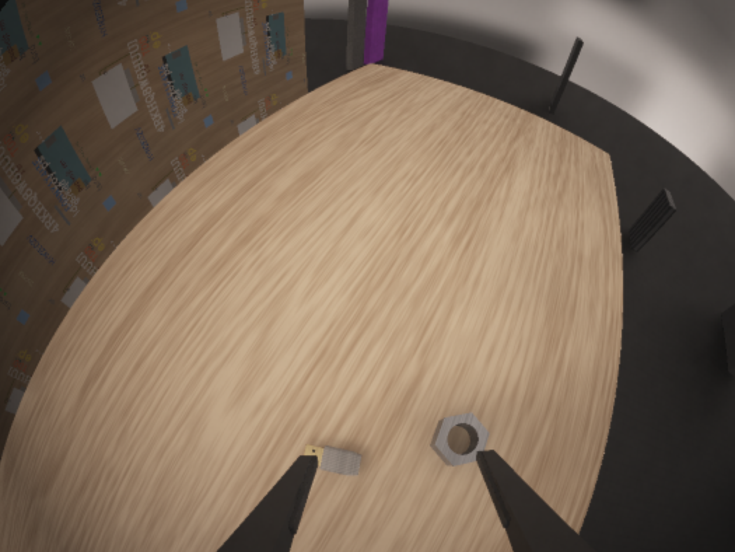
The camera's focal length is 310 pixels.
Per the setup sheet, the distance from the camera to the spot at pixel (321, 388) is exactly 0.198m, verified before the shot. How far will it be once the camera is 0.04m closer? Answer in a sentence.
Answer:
It works out to 0.158m.
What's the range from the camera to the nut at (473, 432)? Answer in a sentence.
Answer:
The depth is 0.17m.
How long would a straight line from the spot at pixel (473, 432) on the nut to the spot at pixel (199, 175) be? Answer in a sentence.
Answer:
It comes to 0.39m.
